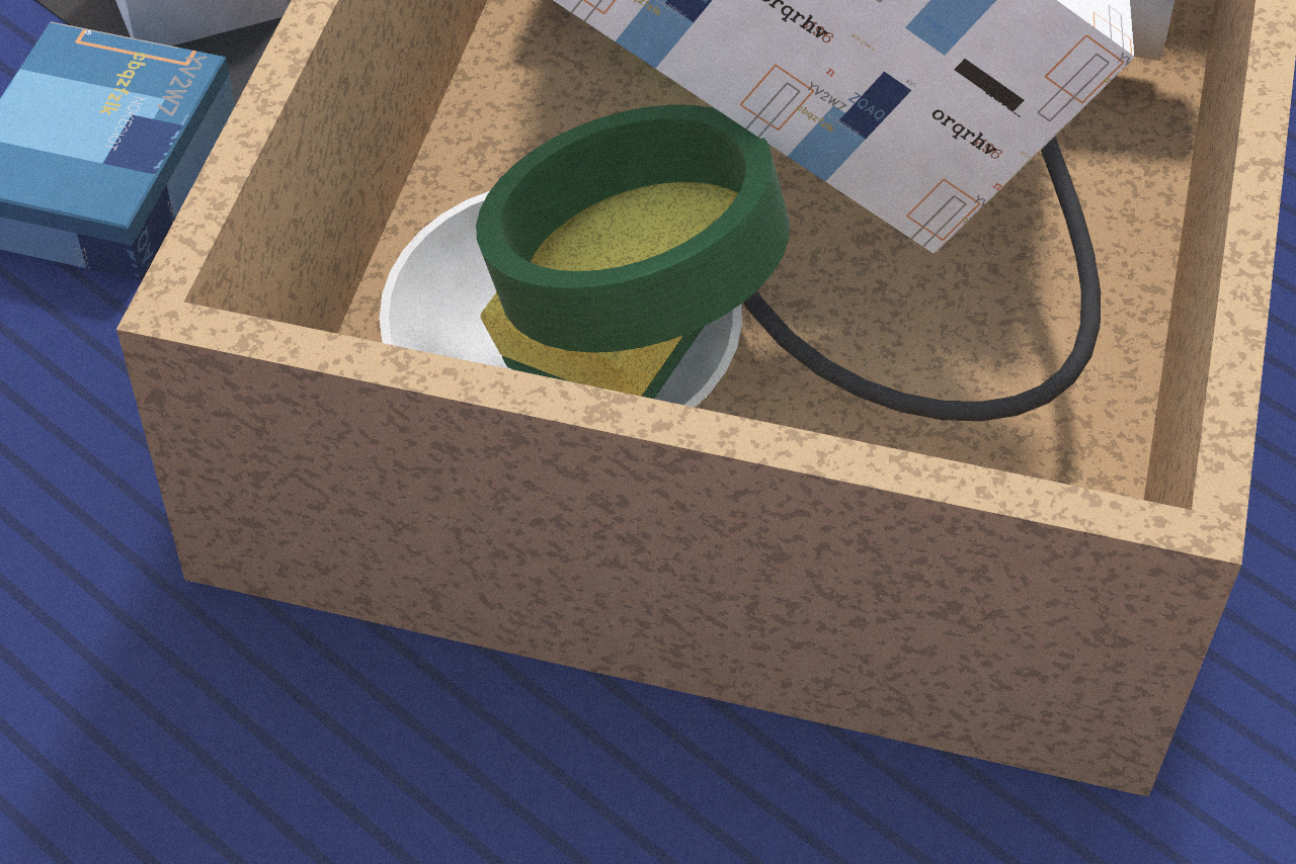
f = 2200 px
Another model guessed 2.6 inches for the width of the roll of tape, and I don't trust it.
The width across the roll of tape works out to 3.5 inches.
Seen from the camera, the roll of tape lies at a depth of 24.5 inches.
